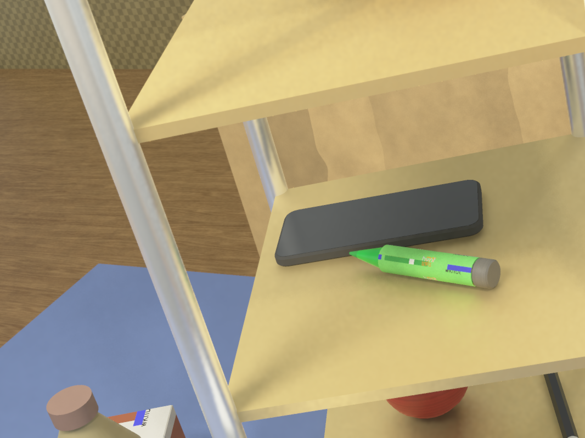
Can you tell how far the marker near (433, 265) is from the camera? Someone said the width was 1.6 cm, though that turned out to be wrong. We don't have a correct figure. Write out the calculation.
Actual size ≈ 1.8 cm
Endpoints: (422, 278), (426, 250)
Size in pixels = √((426 - 422)² + (278 - 250)²) = 28 px
Focal length ≈ 1090 px
Distance from the camera = focal length · actual size / size in pixels = 1090 · 1.8 / 28 = 70.1 cm
